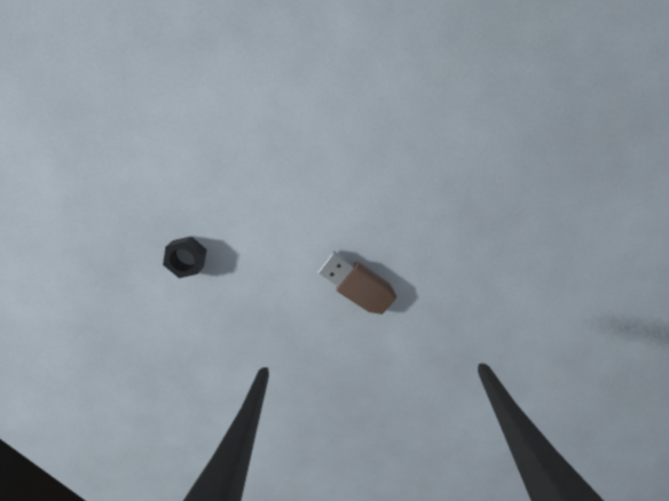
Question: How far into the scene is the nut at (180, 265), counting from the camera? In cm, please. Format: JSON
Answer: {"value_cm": 19.3}

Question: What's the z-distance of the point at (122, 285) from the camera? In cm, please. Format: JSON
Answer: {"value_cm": 20.1}

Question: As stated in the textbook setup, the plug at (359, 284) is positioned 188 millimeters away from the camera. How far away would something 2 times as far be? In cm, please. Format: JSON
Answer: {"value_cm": 37.6}

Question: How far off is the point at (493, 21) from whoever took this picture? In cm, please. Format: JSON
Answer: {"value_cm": 15.7}

